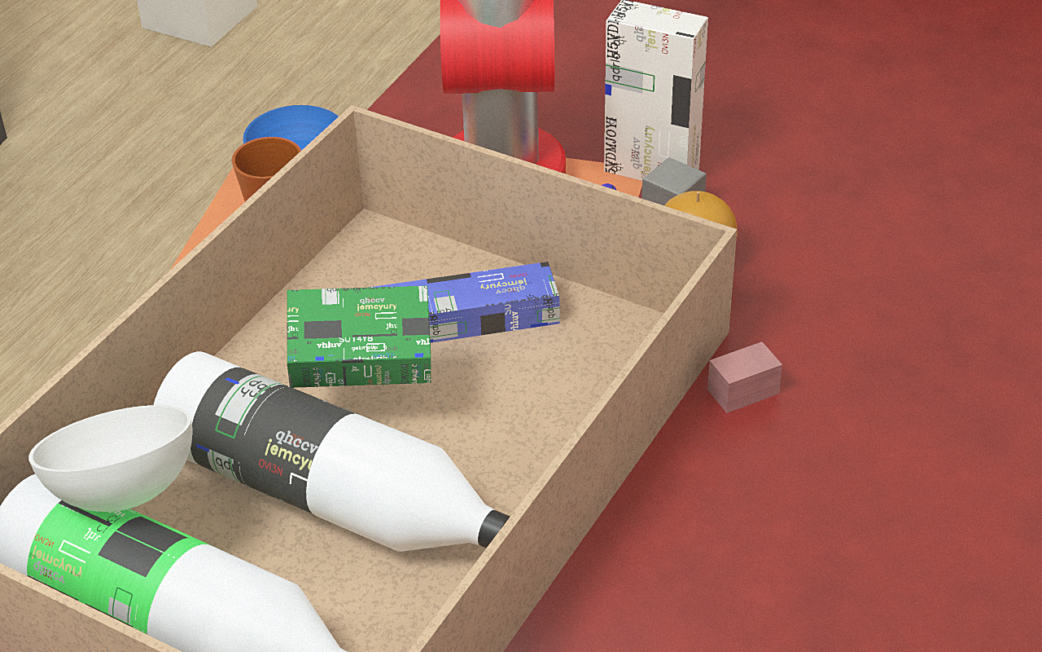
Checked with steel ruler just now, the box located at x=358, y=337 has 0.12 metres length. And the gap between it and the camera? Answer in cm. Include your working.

Physical span ≈ 12.0 cm (your figure)
Opposite edges: (287, 338), (429, 334)
Apparent span = √((429 − 287)² + (338 − 334)²) = 142 px
Focal length ≈ 1740 px
Distance from the camera = focal length × physical span / apparent span = 1740 × 12.0 / 142 = 147.0 cm
